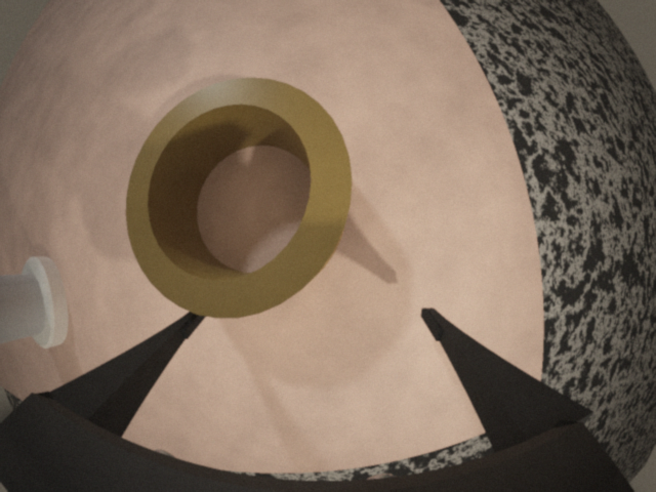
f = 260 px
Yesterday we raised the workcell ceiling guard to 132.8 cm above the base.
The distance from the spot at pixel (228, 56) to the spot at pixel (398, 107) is 13.1 cm.
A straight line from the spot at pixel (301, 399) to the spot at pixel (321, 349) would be 3.7 cm long.
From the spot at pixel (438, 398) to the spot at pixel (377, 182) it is 13.9 cm.
